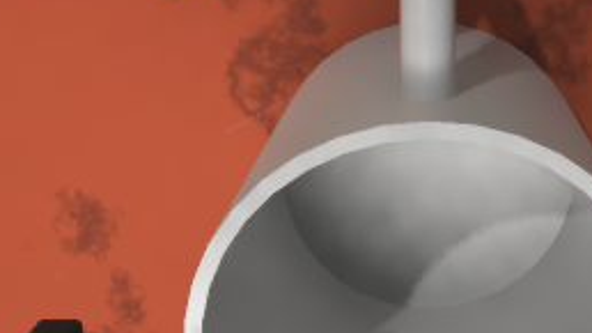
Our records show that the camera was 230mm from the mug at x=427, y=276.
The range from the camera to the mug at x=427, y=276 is 230mm.
